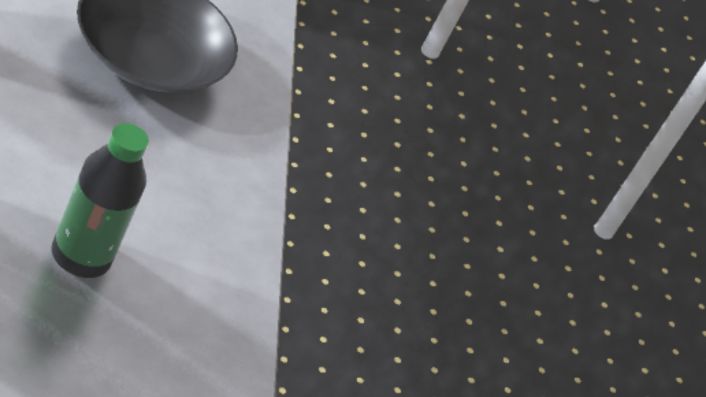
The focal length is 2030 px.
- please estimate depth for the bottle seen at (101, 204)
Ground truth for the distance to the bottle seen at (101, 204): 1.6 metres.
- 1.6 metres
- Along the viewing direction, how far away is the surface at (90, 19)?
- approximately 1.86 metres
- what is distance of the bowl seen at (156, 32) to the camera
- approximately 1.9 metres
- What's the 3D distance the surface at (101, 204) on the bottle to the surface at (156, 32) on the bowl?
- approximately 0.34 metres
